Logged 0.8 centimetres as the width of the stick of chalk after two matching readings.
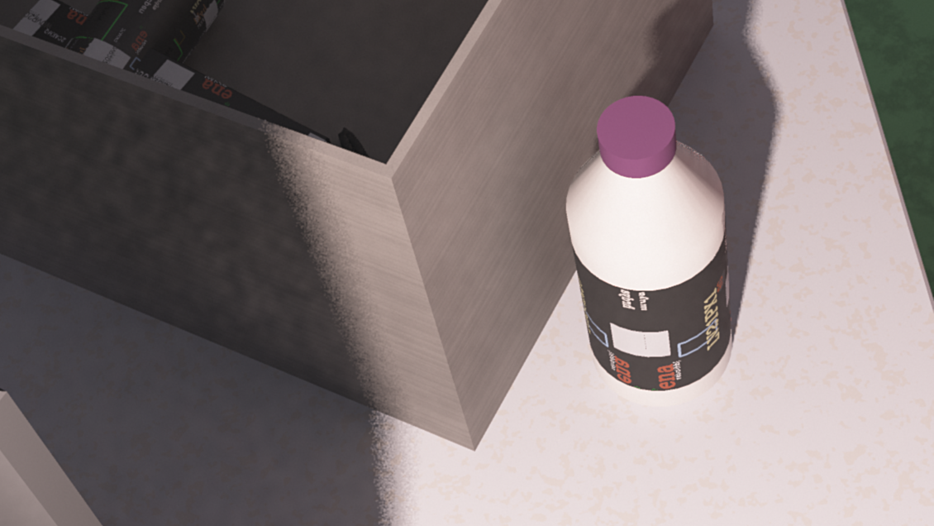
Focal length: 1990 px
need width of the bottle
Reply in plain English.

That'd be about 6.2 centimetres.

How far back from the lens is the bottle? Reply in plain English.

It's about 79 centimetres away.

